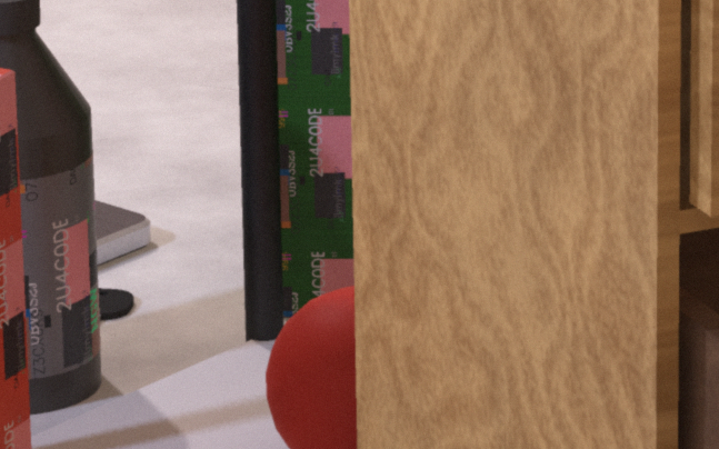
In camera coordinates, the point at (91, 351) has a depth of 1792 mm.
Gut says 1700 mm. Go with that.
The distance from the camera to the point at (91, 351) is 1792 mm.
